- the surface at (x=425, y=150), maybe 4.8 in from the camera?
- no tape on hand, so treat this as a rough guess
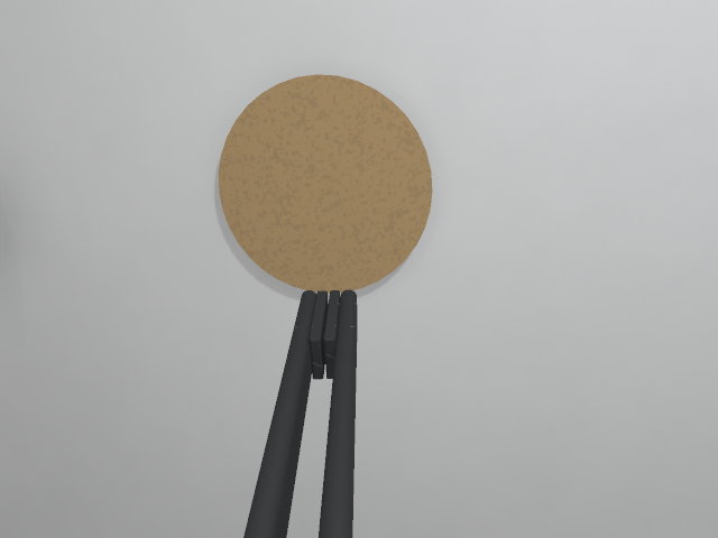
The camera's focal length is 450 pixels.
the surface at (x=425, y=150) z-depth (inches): 8
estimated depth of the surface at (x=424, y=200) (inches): 8.3
